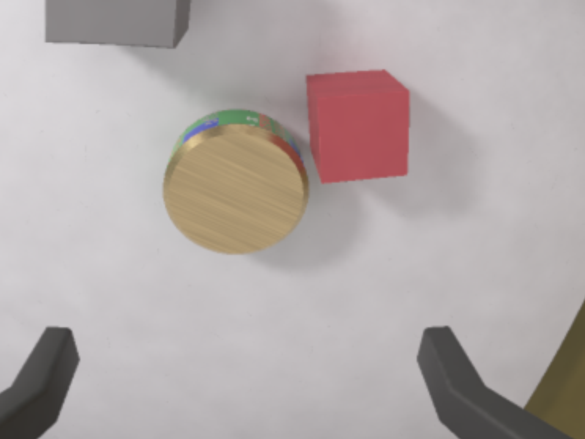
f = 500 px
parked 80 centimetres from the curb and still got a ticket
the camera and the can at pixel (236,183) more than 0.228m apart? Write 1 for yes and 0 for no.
1
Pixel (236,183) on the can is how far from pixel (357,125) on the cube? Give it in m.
Roughly 0.075m.
